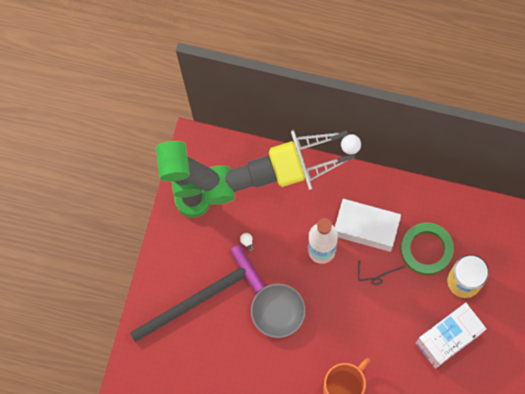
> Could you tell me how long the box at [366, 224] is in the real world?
0.13 m
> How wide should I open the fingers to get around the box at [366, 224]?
0.08 m
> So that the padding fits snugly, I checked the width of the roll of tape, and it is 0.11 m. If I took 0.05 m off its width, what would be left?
0.06 m
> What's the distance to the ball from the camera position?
2.31 m
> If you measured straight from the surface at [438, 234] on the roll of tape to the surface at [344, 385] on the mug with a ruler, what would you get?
0.38 m
